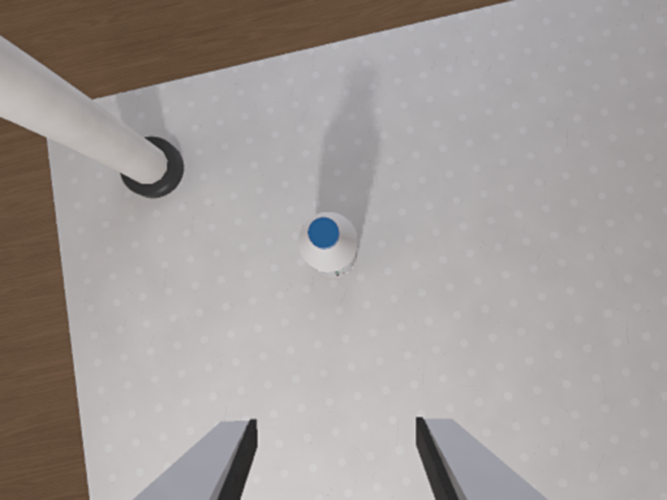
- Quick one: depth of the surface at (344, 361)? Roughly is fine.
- around 53 cm
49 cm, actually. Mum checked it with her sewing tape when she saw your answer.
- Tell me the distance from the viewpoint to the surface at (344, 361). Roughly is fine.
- 49 cm
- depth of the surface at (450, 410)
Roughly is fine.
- around 48 cm
